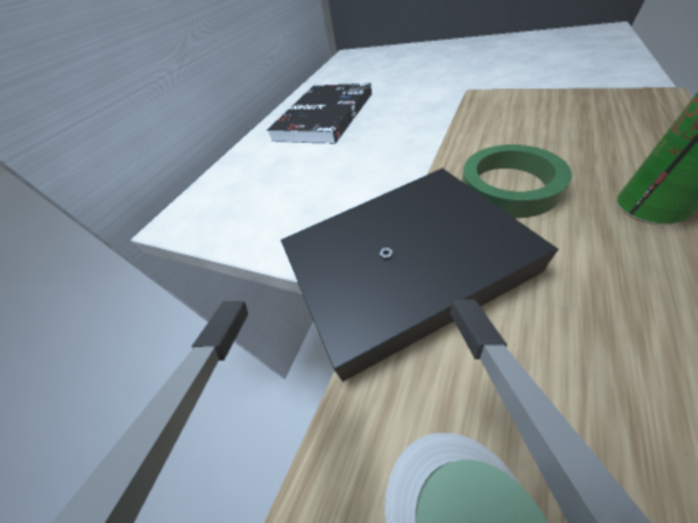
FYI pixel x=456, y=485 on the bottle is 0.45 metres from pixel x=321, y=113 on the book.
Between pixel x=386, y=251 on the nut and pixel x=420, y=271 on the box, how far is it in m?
0.03

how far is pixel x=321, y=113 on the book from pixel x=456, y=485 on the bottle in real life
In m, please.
0.45

